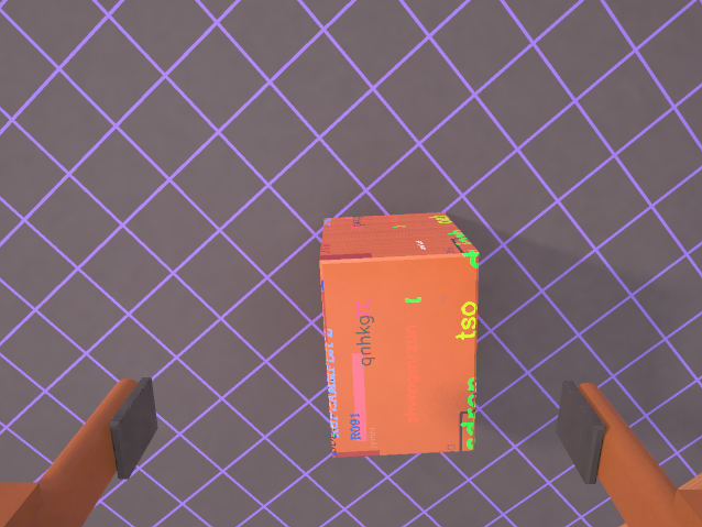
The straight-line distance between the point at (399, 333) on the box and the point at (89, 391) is 5.3 inches.
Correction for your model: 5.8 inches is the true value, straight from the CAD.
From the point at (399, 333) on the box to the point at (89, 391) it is 5.8 inches.
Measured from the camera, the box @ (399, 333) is 6.5 inches away.
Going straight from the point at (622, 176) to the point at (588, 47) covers 2 inches.
